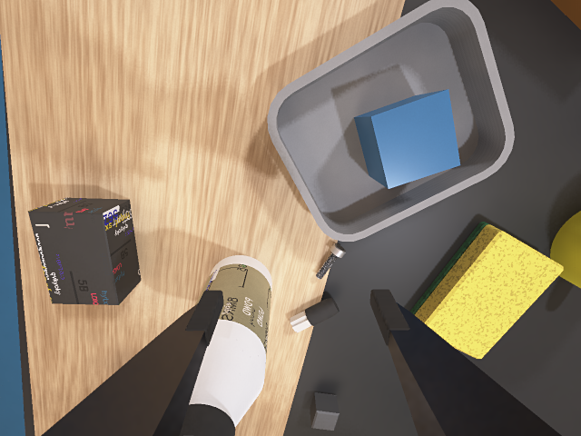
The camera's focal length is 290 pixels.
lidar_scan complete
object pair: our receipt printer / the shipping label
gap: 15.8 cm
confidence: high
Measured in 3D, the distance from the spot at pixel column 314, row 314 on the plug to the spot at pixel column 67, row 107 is 23.1 cm.
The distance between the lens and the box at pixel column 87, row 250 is 19.2 cm.
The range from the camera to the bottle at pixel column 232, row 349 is 14.4 cm.
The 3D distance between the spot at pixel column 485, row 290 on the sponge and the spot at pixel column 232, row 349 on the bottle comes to 19.2 cm.
